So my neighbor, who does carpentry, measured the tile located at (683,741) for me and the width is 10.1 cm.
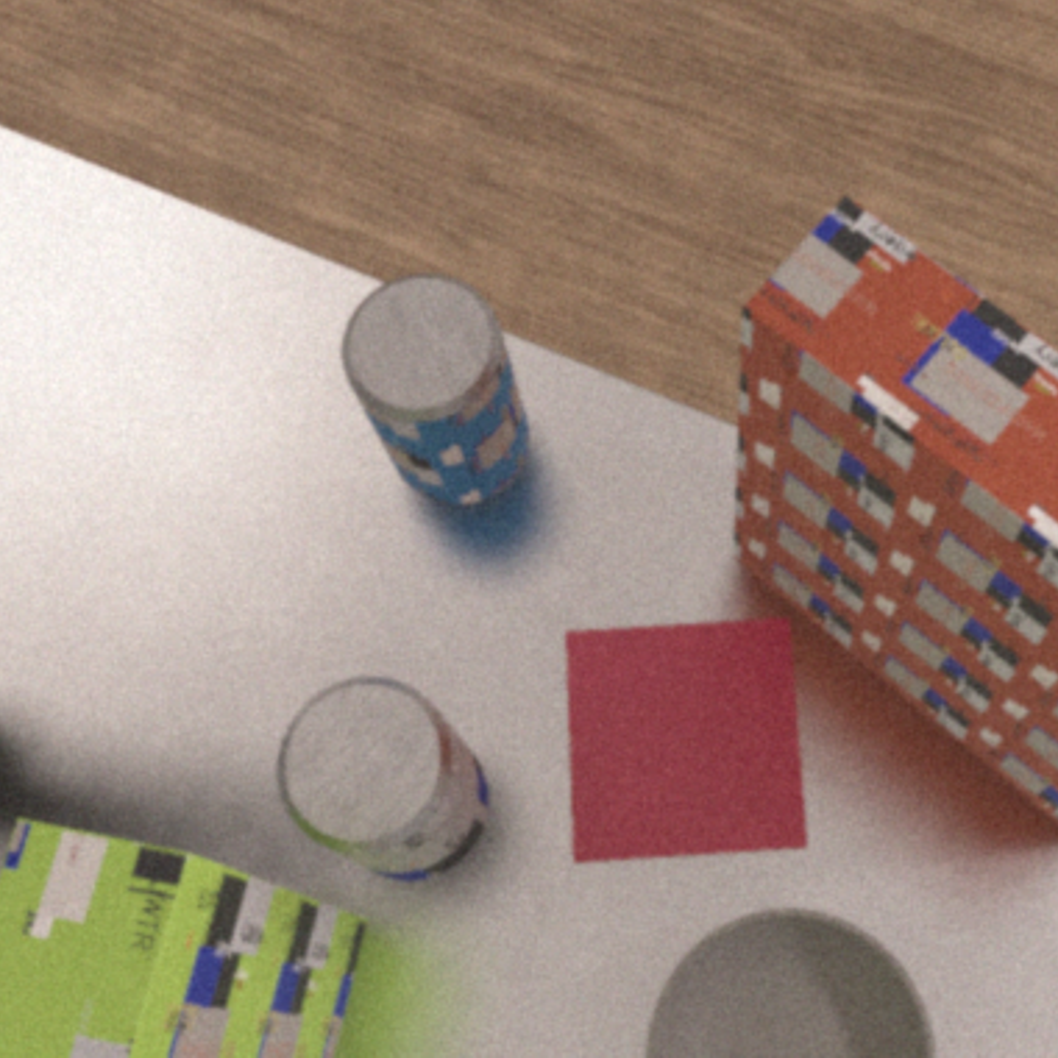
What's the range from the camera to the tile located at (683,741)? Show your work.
Actual size = 10.1 cm (as stated)
Edges: (569, 747), (797, 733)
Size in pixels = sqrt((797 - 569)^2 + (747 - 733)^2) = 228 px
Focal length: about 1730 px
Distance from the camera = focal length * actual size / size in pixels = 1730 * 10.1 / 228 = 76.6 cm
